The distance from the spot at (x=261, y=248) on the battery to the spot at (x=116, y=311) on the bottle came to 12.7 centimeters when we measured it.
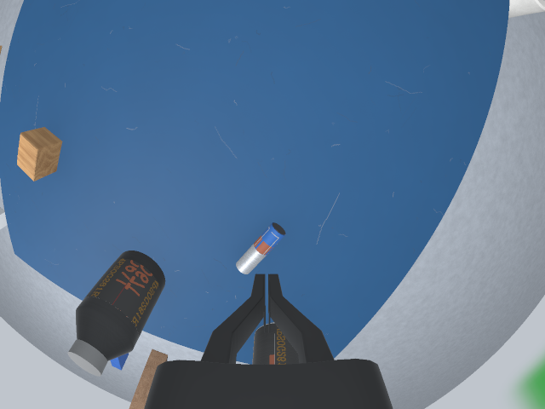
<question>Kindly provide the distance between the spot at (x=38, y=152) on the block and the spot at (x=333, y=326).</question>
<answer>around 35.1 centimeters</answer>
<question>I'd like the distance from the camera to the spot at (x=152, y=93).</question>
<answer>around 15.3 centimeters</answer>
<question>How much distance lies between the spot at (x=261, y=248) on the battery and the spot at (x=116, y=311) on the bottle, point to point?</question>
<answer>12.7 centimeters</answer>
